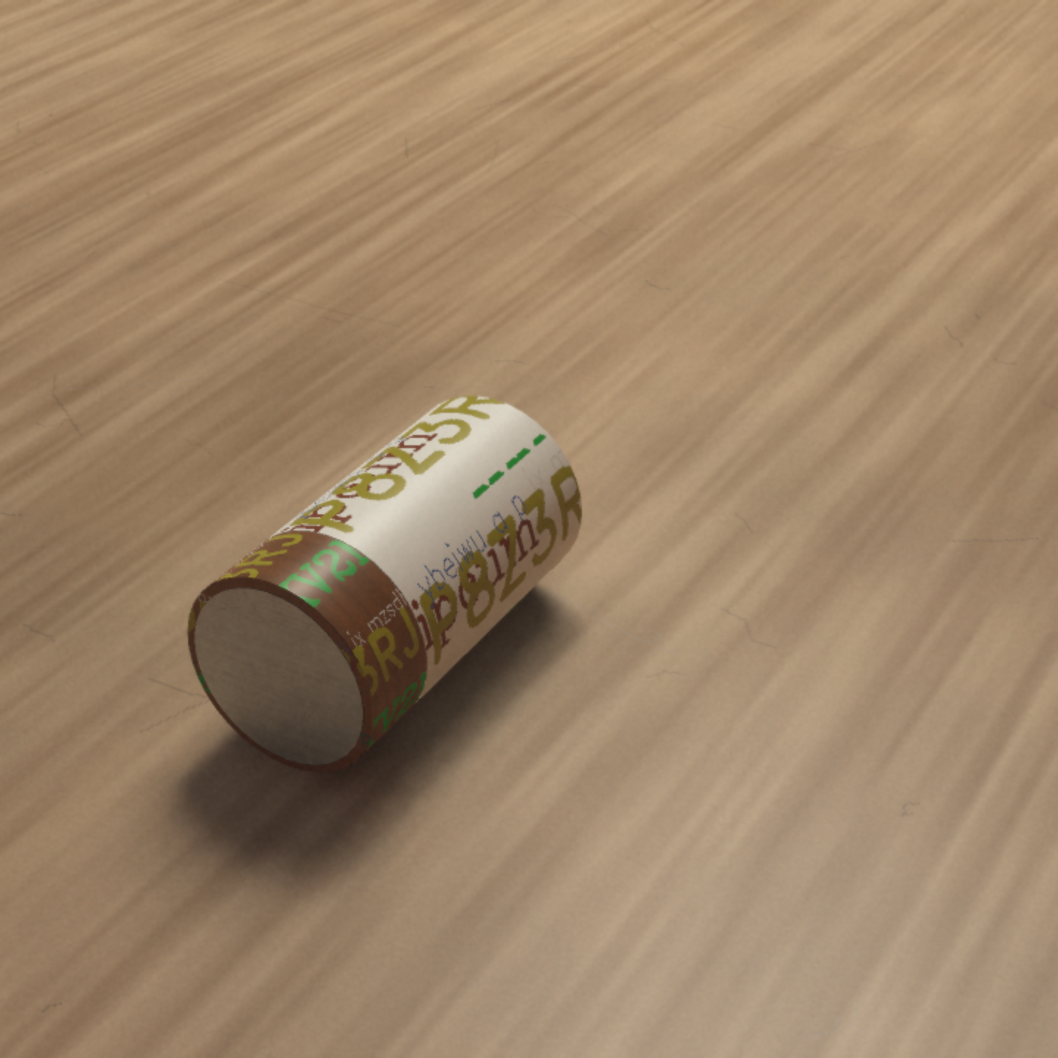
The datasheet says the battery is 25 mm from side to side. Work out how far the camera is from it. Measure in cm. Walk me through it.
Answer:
Actual size ≈ 2.5 cm (given)
Edge pixels: (316, 502), (461, 656)
Apparent size = √((461 − 316)² + (656 − 502)²) = 212 px
Focal length ≈ 1920 px
Depth = focal length × actual size ÷ apparent size = 1920 × 2.5 ÷ 212 = 22.6 cm
